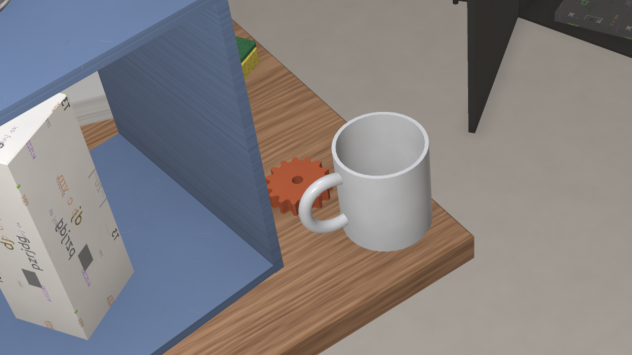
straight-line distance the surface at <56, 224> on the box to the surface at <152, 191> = 7 inches
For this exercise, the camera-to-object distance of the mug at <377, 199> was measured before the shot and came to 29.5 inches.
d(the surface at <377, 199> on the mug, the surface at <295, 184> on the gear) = 4.2 inches
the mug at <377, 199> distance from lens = 29.5 inches
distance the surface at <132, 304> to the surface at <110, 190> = 5.2 inches
